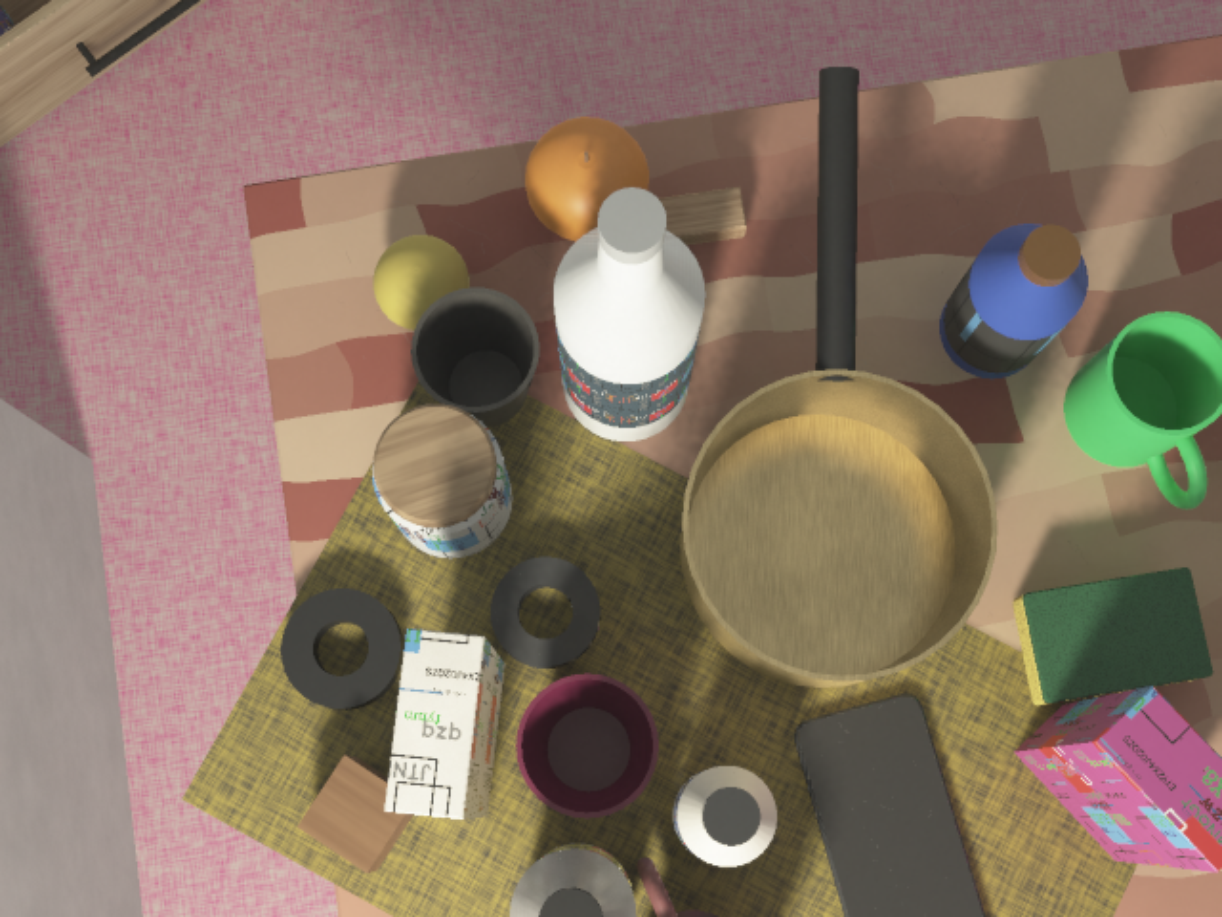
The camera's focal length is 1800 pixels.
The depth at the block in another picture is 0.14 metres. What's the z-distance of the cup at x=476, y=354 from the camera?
roughly 1.079 metres
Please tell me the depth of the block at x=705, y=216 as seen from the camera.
roughly 1.077 metres
